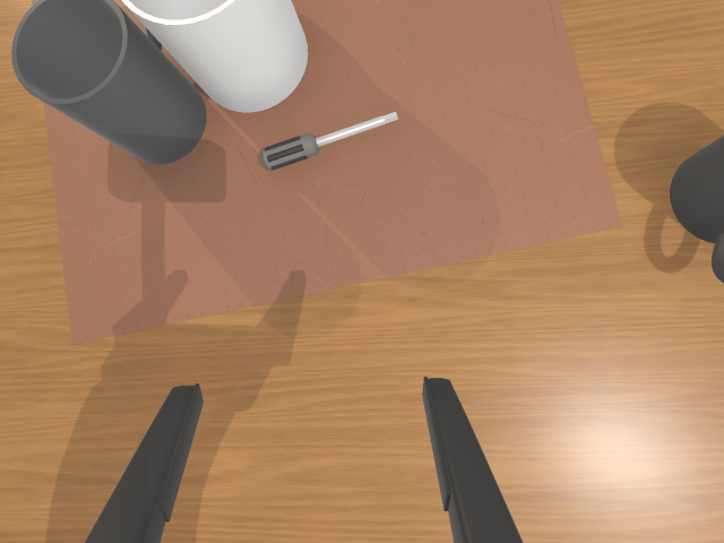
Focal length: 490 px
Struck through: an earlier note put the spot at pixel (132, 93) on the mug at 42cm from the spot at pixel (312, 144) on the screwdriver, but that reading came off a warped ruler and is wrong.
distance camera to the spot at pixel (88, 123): 31cm.
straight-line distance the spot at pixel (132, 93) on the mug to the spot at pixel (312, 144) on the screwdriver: 12cm.
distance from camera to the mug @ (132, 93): 30cm.
